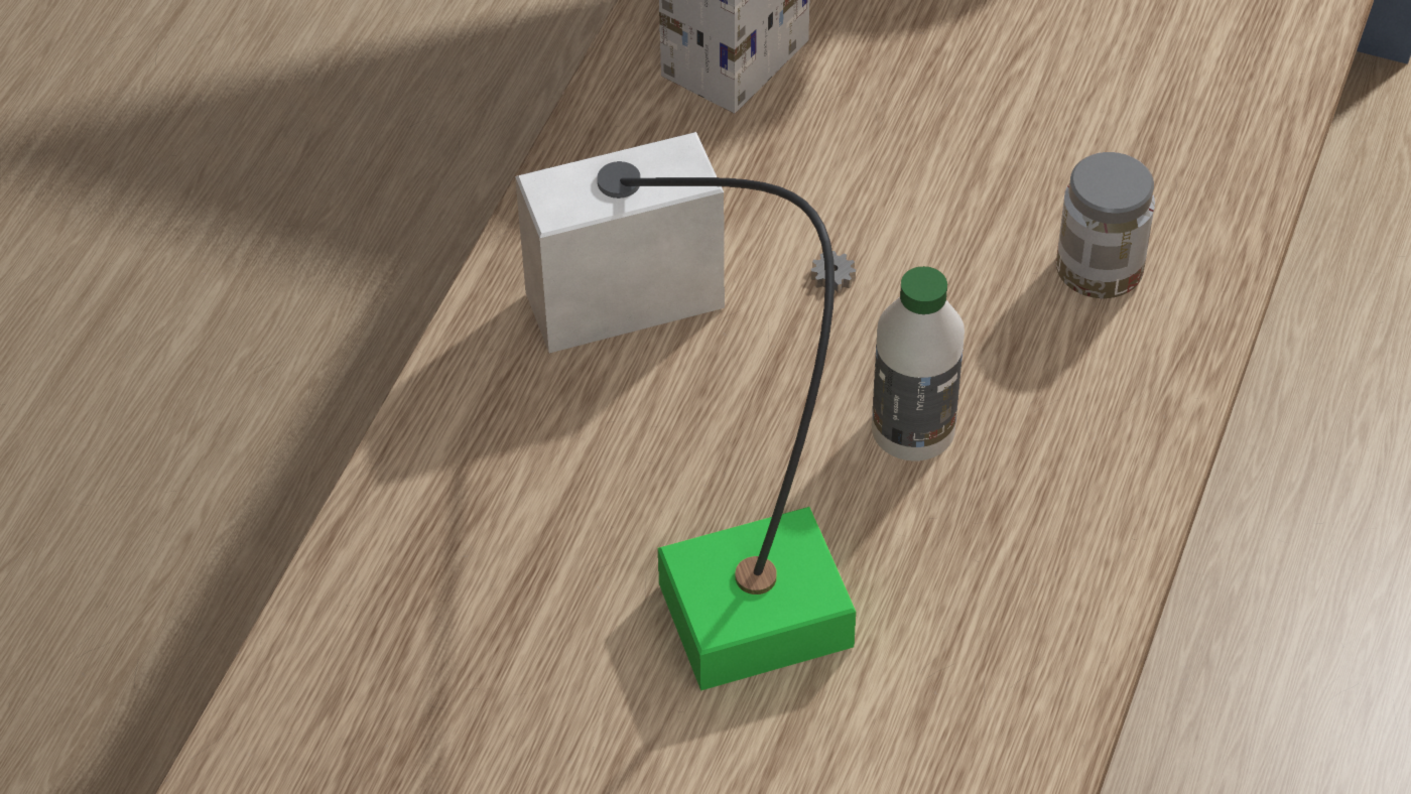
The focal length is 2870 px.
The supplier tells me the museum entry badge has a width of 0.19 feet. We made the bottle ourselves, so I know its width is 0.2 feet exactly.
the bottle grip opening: 0.2 feet
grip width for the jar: 0.2 feet
